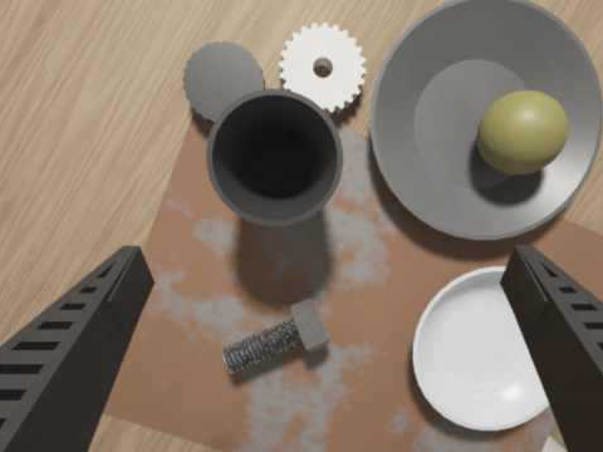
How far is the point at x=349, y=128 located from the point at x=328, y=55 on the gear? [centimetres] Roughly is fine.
5
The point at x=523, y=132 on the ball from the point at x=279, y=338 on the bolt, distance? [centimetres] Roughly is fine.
20
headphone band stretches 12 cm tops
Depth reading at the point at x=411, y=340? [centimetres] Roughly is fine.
29
